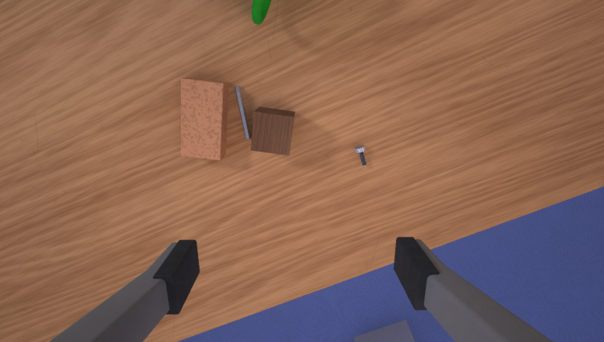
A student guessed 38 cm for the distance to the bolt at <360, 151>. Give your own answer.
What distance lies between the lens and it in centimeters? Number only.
42.4
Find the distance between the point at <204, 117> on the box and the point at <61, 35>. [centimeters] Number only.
20.3
